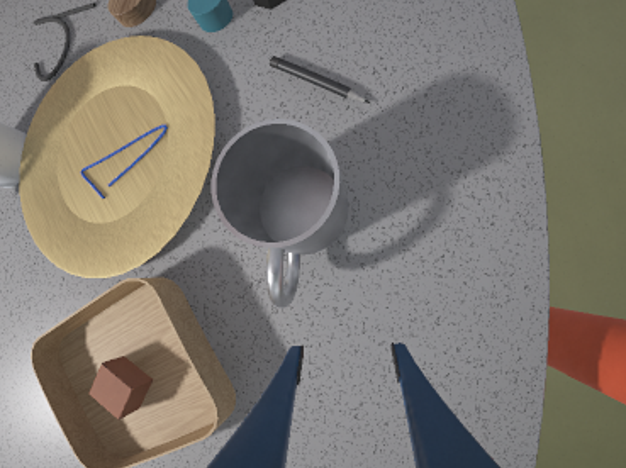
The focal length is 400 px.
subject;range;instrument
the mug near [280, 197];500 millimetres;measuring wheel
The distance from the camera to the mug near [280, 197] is 500 millimetres.
